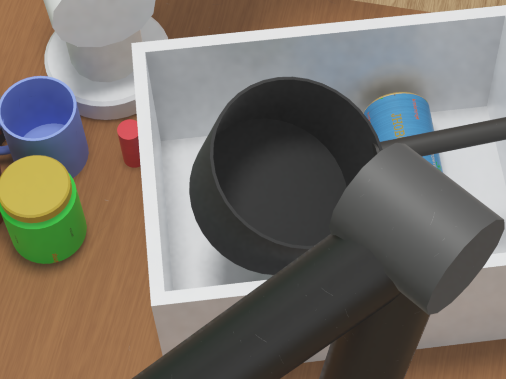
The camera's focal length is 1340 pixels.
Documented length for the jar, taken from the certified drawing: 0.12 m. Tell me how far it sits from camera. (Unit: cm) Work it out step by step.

Physical size = 12.0 cm (from the question)
Edges: (24, 157), (58, 261)
Apparent size = √((58 - 24)² + (261 - 157)²) = 109 px
Depth = focal length × physical size / apparent size = 1340 × 12.0 / 109 = 147.5 cm
